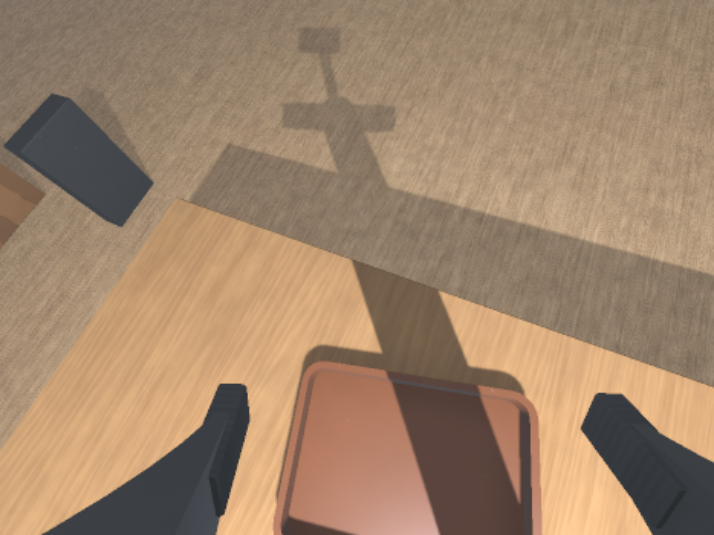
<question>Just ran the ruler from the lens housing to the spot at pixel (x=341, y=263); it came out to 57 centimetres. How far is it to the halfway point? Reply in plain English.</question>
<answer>That would be 28.5 centimetres.</answer>
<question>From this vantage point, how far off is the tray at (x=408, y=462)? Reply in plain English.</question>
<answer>The distance between the lens and the tray at (x=408, y=462) is 44.6 centimetres.</answer>
